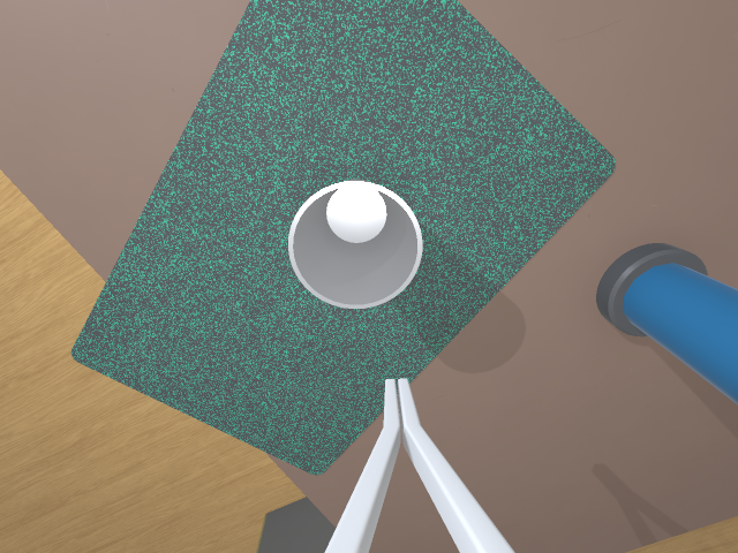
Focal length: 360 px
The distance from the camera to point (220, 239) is 31.6 centimetres.
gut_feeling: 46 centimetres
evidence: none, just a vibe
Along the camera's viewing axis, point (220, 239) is 31.6 centimetres out.
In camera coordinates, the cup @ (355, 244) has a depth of 31.3 centimetres.
